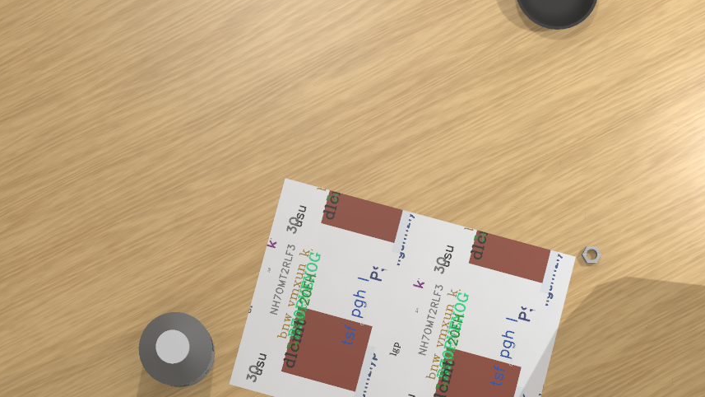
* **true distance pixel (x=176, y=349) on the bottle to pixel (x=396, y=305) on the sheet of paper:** 0.3 m
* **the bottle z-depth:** 1.9 m
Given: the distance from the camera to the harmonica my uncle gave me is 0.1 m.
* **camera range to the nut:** 2.1 m
